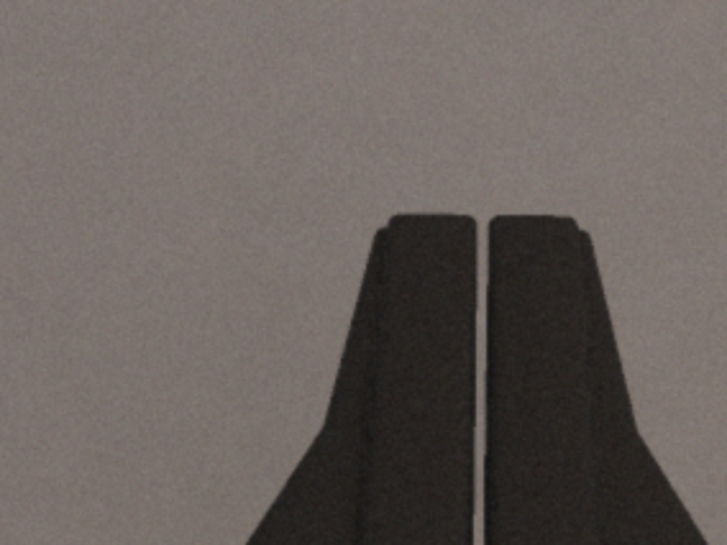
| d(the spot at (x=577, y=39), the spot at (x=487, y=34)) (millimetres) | 15 |
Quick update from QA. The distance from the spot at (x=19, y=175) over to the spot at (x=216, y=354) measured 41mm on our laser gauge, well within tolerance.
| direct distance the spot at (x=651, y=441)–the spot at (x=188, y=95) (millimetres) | 92 |
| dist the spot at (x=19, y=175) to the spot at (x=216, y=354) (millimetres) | 41 |
